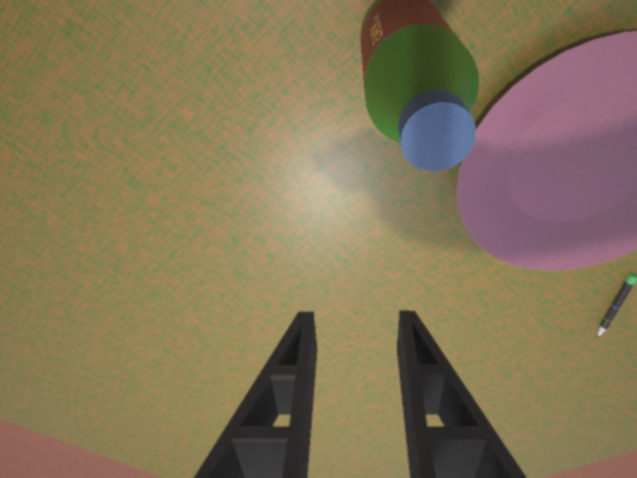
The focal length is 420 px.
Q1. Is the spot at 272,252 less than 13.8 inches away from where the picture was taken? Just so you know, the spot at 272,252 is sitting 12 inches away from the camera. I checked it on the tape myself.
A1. Yes.

